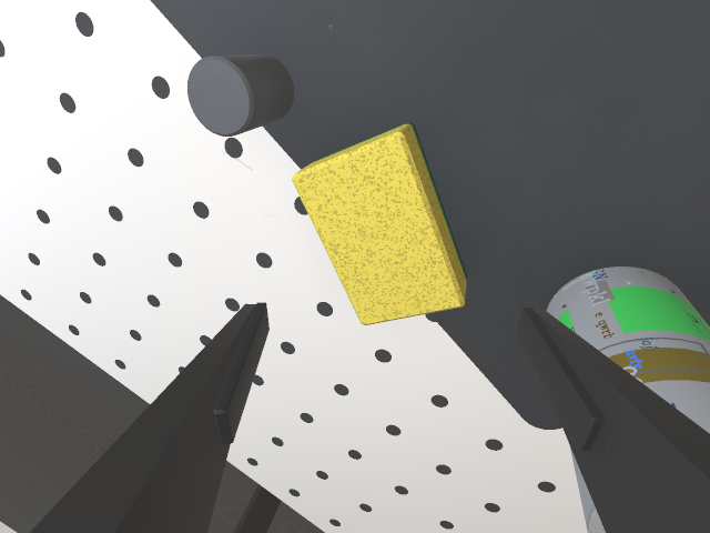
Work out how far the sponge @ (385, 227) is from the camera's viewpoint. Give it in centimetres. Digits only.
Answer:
19.4
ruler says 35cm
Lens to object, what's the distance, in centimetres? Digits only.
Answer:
35
